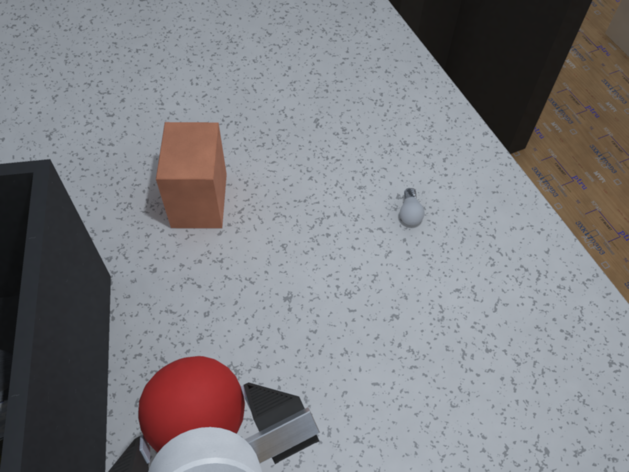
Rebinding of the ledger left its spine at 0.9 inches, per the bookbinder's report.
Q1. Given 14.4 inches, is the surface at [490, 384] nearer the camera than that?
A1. Nope

